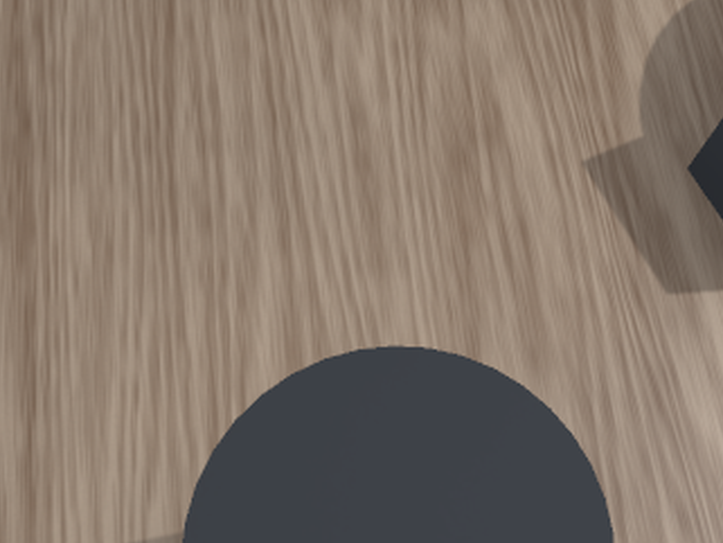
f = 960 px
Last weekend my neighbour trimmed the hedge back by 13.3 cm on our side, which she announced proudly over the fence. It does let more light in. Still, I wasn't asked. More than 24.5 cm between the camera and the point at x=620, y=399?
No
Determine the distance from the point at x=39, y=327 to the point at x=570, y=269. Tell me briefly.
Measured point to point, the point at x=39, y=327 and the point at x=570, y=269 are 11.7 cm apart.
